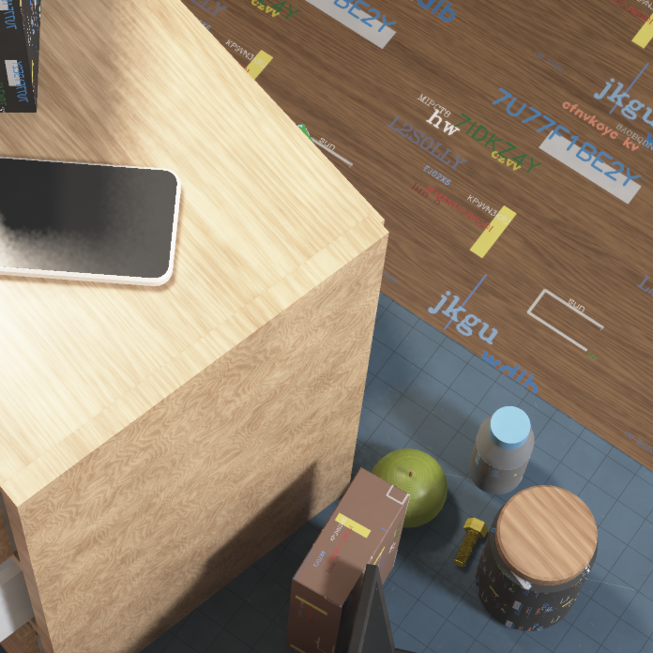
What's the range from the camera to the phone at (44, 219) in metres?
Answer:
1.3 metres
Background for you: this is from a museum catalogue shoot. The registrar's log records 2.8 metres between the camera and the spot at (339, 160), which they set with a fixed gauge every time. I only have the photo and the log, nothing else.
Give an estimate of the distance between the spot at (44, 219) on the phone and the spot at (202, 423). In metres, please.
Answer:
0.16 metres
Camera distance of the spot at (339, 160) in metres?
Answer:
2.8 metres
